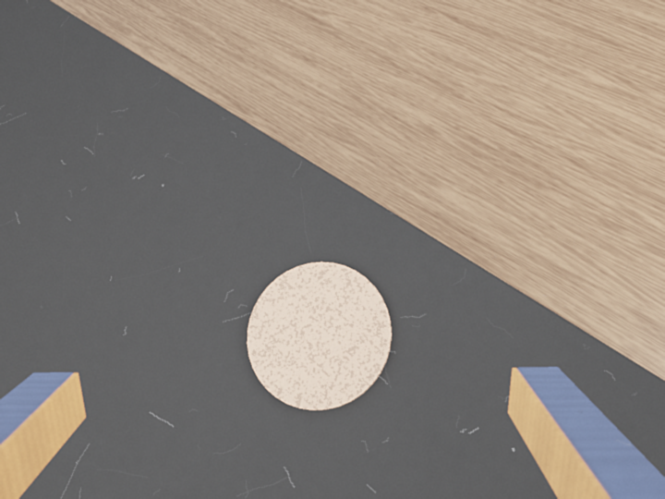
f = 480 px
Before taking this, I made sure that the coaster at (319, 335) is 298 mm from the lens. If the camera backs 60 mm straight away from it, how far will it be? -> 358 mm
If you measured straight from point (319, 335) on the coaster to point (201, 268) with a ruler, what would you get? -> about 100 mm
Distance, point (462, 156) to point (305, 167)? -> about 1069 mm
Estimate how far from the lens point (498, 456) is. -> about 260 mm
